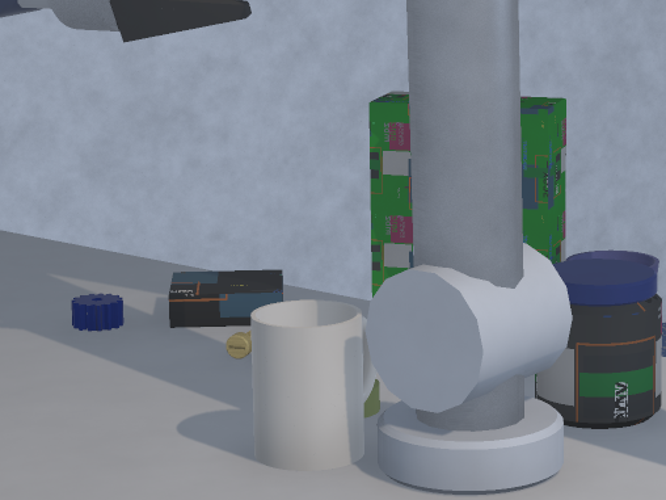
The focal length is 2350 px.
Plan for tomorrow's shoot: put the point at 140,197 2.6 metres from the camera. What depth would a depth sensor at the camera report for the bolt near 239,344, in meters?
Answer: 1.79 metres
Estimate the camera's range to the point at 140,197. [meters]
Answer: 4.66 metres
